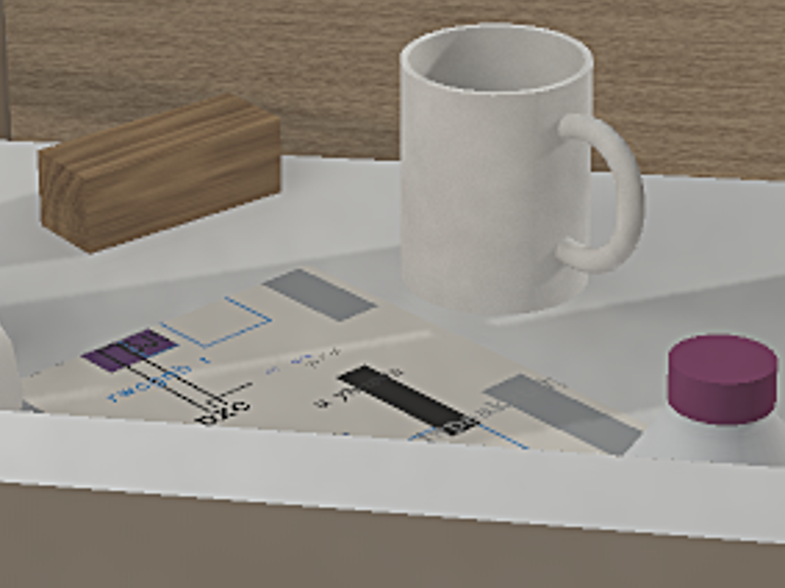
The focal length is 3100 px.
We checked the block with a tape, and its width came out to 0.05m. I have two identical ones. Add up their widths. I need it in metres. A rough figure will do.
0.1
